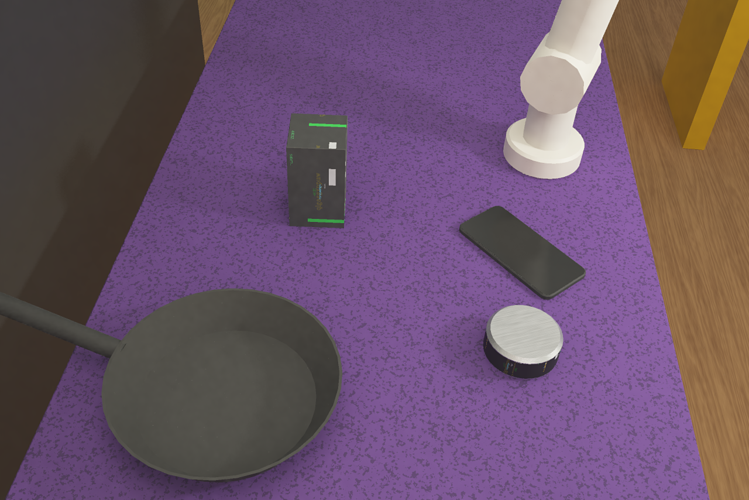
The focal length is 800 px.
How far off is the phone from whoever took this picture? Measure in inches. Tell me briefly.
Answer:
40.1 inches or so.
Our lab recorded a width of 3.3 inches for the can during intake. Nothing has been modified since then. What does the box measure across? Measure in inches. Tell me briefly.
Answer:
2.9 inches
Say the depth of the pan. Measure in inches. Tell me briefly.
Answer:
Depth: 34.3 inches.
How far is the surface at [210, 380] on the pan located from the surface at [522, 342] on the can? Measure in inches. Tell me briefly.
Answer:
I get 13.5 inches.
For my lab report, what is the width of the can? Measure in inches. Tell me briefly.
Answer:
The stated value is 3.3 inches.
